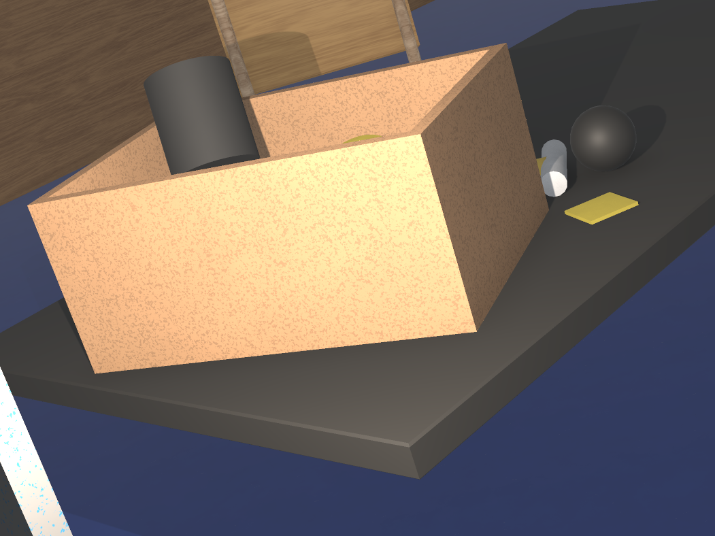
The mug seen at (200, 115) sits 46.9 in from the camera.
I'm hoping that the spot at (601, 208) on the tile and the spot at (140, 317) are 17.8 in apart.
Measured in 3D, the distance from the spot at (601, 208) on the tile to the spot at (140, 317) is 17.2 in.
